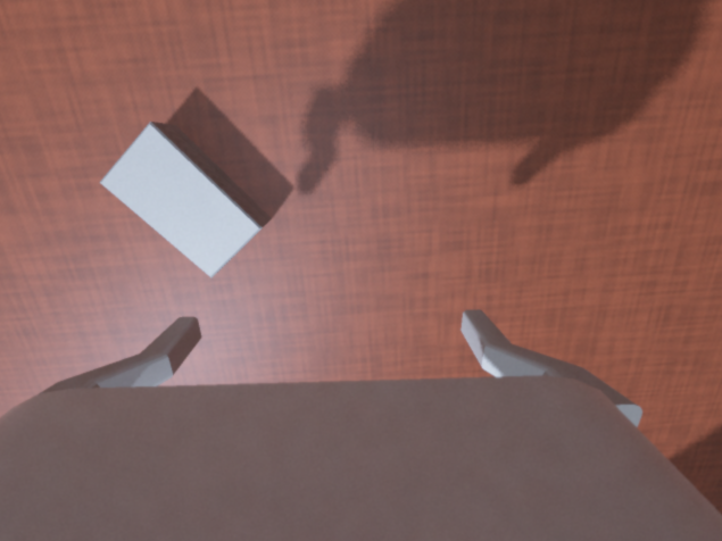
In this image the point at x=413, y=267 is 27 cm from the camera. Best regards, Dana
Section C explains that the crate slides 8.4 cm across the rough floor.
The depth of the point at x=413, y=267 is 27 cm.
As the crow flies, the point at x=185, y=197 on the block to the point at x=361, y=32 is 15.2 cm.
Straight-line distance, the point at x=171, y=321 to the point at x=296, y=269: 11.3 cm.
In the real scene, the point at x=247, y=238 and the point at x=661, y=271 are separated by 32.7 cm, point to point.
